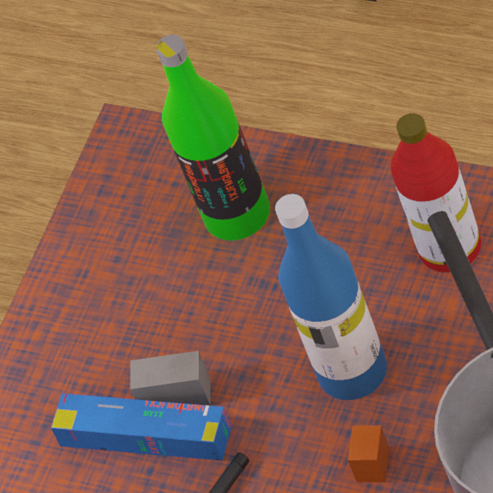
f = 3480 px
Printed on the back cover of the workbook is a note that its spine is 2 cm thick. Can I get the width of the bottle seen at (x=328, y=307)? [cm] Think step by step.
Depth ≈ 356.0 cm
Edge pixels: (289, 309), (358, 283)
Size in pixels = √((358 − 289)² + (309 − 283)²) = 74 px
Actual size = depth × size in pixels ÷ focal length = 356.0 × 74 ÷ 3480 = 7.6 cm
